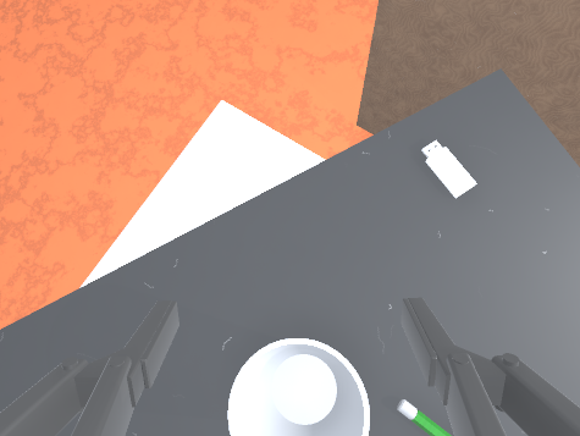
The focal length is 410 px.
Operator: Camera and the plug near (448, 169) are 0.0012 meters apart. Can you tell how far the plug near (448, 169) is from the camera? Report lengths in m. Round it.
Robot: Roughly 0.32 meters. The 0.0012 meters figure must have the wrong number or unit.
